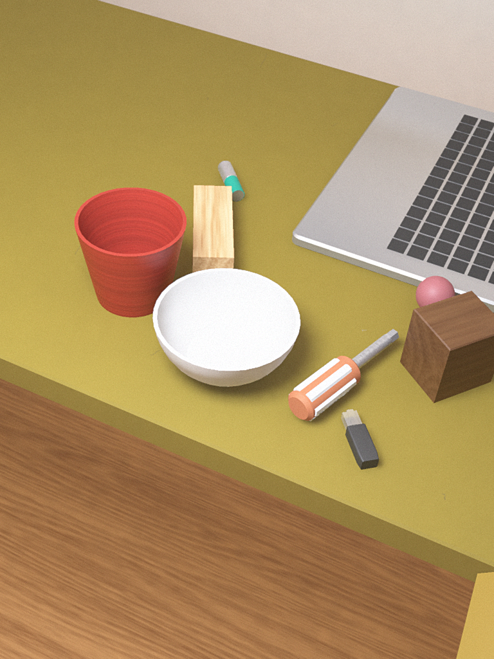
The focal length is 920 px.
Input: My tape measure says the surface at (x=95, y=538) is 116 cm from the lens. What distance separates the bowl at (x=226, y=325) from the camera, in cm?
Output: 59.9 centimetres.
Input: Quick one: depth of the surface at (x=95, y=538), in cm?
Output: 116 centimetres.
